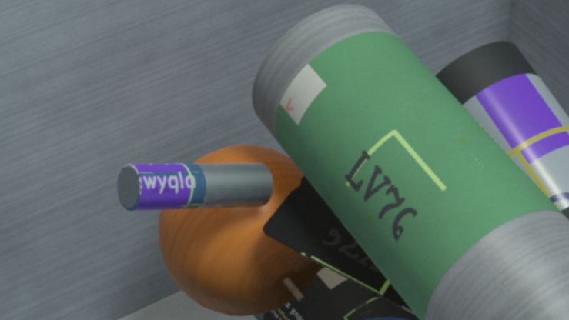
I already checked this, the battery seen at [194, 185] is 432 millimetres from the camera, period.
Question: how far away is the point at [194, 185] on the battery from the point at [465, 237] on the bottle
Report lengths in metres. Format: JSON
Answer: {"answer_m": 0.09}

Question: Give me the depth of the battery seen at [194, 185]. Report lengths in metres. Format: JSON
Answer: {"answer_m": 0.432}

